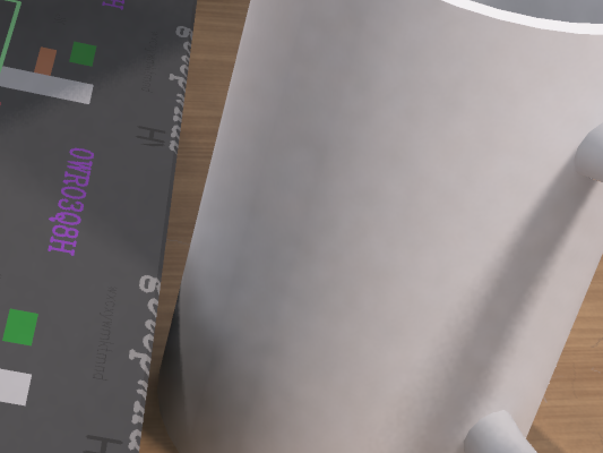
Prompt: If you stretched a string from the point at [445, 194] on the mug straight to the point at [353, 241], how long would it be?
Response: approximately 1.7 cm

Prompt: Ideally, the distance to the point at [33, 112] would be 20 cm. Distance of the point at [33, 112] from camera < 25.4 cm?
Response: no

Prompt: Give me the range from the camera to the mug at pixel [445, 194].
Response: approximately 26 cm

